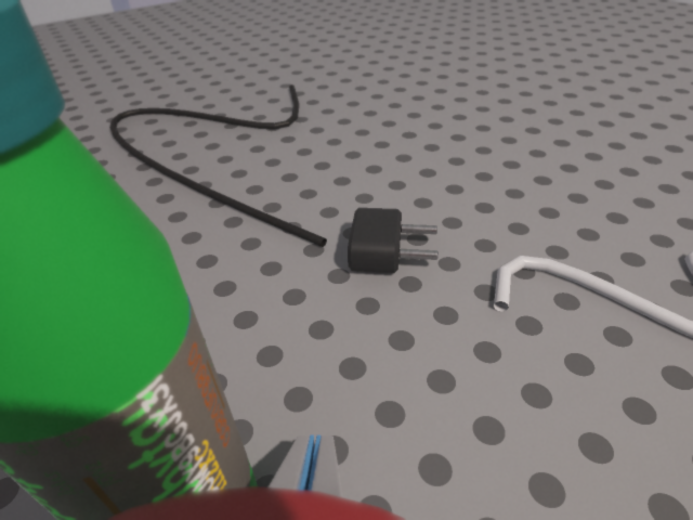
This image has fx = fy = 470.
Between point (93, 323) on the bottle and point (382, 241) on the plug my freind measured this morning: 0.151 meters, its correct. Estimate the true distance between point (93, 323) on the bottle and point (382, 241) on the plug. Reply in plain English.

It's 0.151 meters.

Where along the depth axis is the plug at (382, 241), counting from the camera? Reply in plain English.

Depth: 0.208 meters.

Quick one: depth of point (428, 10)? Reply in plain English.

0.585 meters.

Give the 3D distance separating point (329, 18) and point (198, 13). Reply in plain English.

Straight line: 0.187 meters.

